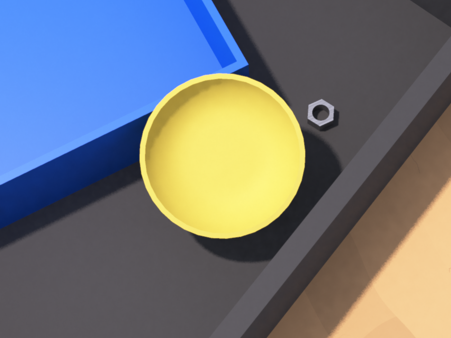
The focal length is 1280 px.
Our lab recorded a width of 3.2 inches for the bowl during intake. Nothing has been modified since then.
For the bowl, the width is 3.2 inches.
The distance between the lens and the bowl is 25.5 inches.
